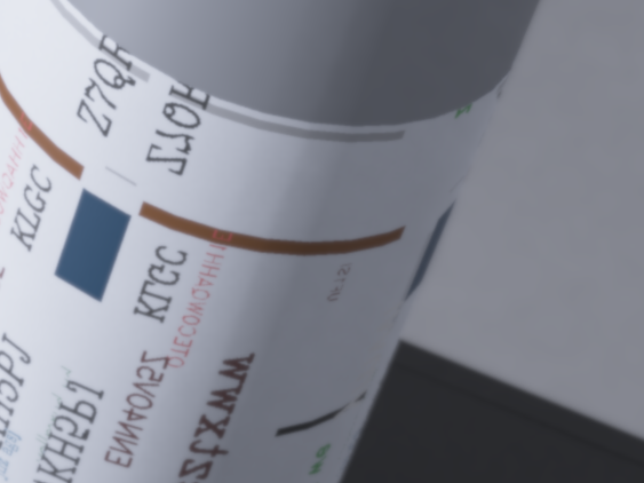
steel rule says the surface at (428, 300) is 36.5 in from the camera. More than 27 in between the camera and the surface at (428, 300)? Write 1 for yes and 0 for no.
1

